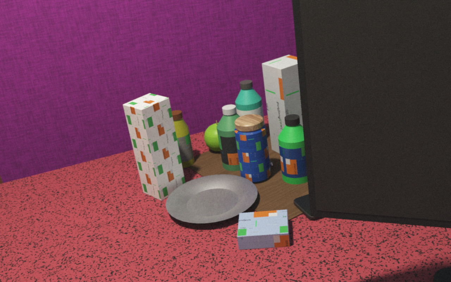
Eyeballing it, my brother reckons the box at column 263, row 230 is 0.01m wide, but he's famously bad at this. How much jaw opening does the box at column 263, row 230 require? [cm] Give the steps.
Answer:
Depth ≈ 92.9 cm
Endpoints: (237, 231), (288, 227)
Span in pixels = √((288 − 237)² + (231 − 227)²) = 51 px
Focal length ≈ 540 px
True span = depth × span in pixels / focal length = 92.9 × 51 / 540 = 8.8 cm
